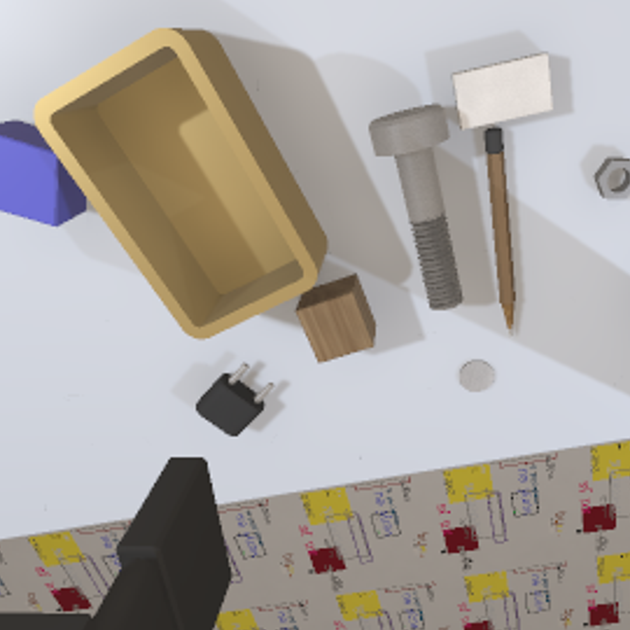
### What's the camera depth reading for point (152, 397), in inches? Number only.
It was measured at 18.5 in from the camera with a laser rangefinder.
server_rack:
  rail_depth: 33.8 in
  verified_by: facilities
18.5

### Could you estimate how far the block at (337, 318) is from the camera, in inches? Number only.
15.3

